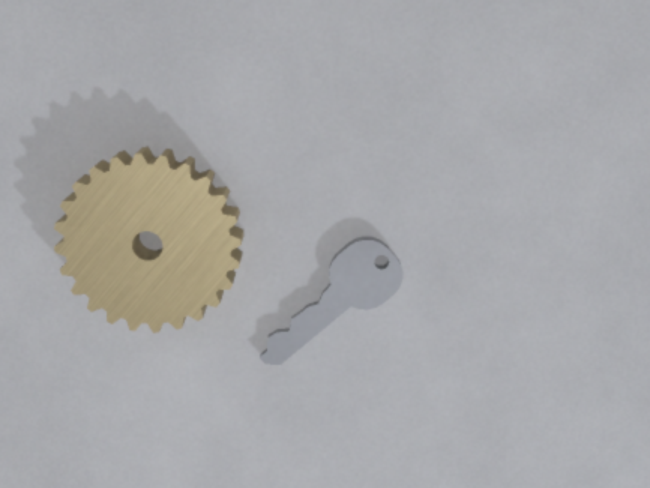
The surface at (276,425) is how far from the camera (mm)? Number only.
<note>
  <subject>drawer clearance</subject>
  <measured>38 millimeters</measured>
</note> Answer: 250
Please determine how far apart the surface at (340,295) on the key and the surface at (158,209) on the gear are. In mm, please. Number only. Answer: 53
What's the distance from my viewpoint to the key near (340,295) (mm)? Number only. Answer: 235
